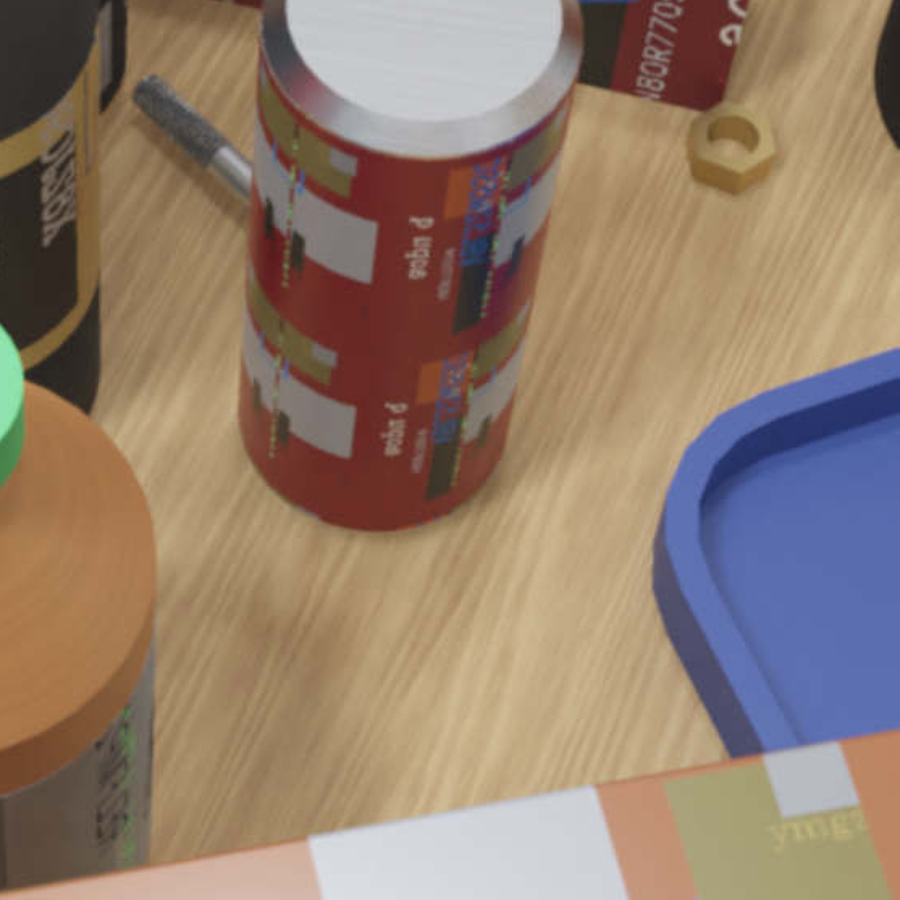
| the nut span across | 1.8 centimetres. |
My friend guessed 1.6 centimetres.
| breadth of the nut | 1.8 centimetres. |
